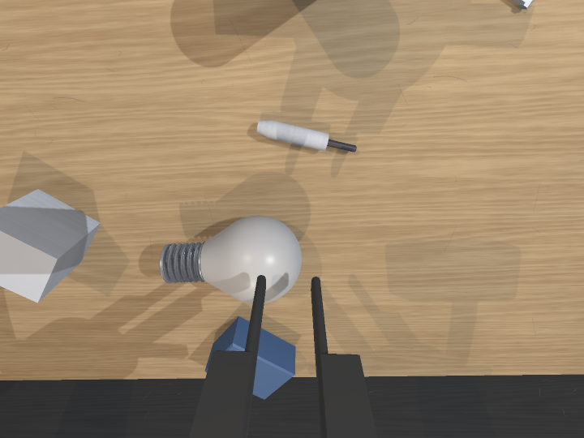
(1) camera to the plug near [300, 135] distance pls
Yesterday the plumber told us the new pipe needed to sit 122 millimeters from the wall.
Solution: Relative to the camera, the plug near [300, 135] sits at a depth of 173 millimeters.
